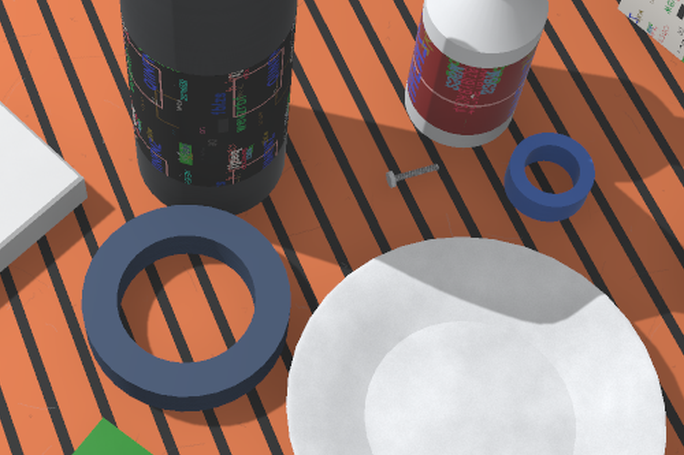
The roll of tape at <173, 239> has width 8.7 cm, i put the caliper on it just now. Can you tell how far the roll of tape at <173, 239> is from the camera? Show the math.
Real size = 8.7 cm (from the question)
Endpoints: (82, 308), (289, 308)
Size in pixels = 289 - 82 = 207 px
Focal length ≈ 1450 px
Distance from the camera = focal length × real size / size in pixels = 1450 × 8.7 / 207 = 60.9 cm
